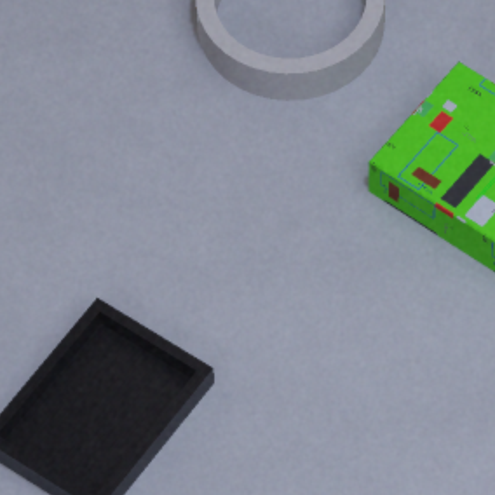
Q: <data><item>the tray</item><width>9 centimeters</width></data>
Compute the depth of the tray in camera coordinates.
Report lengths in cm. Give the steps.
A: Physical span = 9.0 cm (your figure)
Edge pixels: (36, 486), (157, 335)
Apparent span = sqrt((157 - 36)^2 + (486 - 335)^2) = 193 px
Focal length ≈ 3770 px
Distance from the camera = focal length * physical span / apparent span = 3770 * 9.0 / 193 = 175.8 cm
